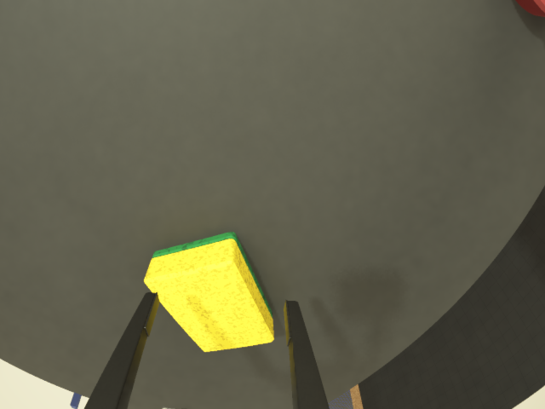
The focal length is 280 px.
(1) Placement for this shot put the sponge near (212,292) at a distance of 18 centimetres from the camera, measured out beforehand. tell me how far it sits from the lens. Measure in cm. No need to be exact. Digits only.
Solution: 18
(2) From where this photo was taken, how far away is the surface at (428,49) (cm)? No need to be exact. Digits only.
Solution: 14
